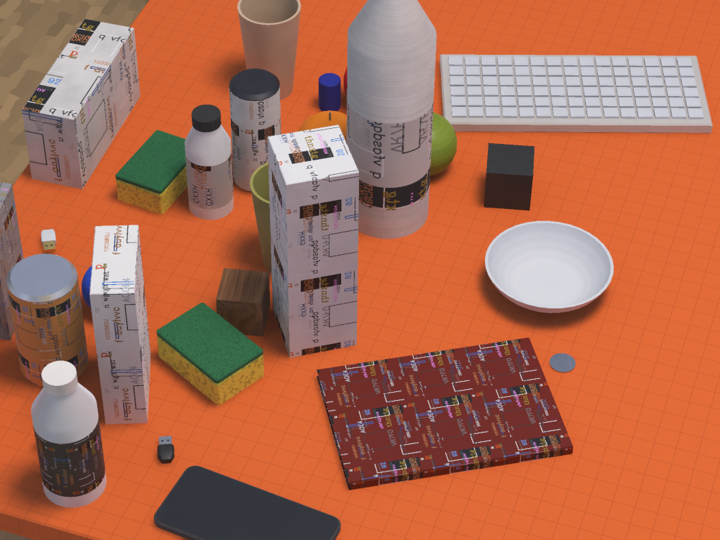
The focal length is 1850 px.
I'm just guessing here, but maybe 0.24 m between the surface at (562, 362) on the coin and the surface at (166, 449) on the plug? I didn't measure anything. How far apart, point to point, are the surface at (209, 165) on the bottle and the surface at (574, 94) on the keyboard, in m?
0.45 m
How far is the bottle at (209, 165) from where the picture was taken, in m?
1.92 m
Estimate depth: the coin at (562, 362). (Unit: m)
1.82 m
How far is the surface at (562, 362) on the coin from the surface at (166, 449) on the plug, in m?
0.4 m
